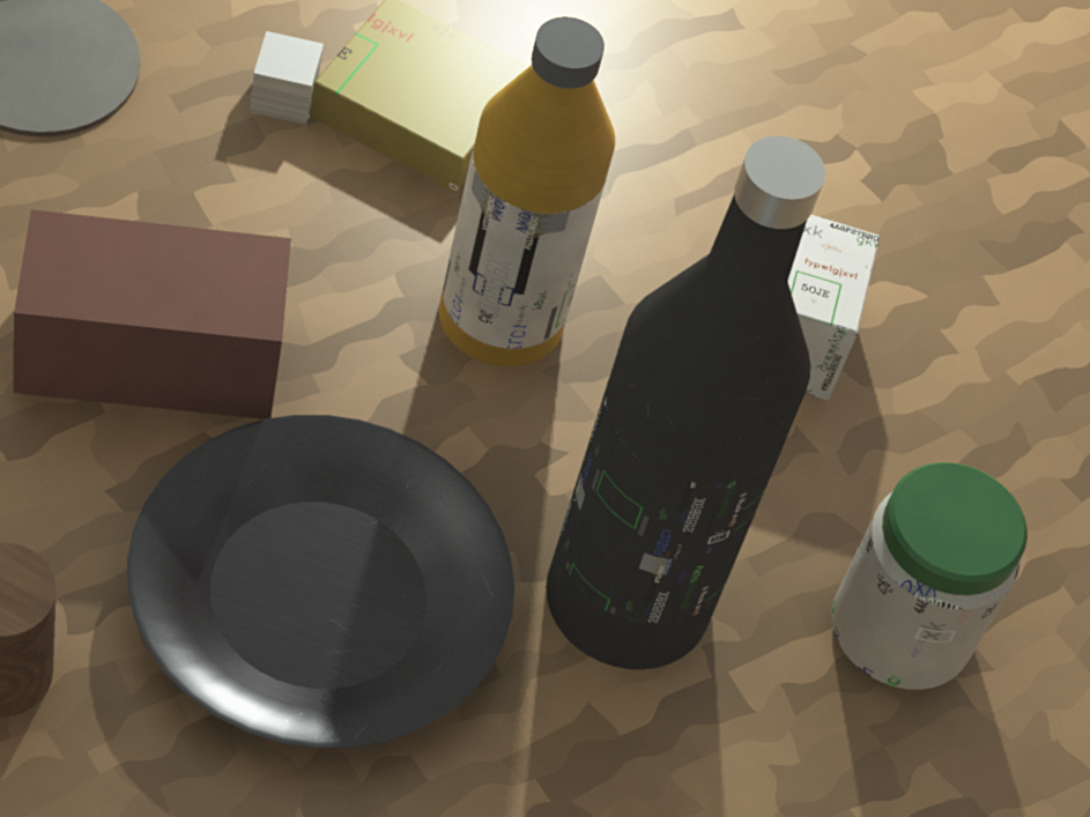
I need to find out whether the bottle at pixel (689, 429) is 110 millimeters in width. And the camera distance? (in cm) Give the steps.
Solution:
Physical size: about 7.4 cm
Edge pixels: (611, 371), (789, 430)
Size in the image = sqrt((789 - 611)^2 + (430 - 371)^2) = 188 px
Focal length: about 2650 px
Distance = focal length * physical size / size in the image = 2650 * 7.4 / 188 = 104.3 cm
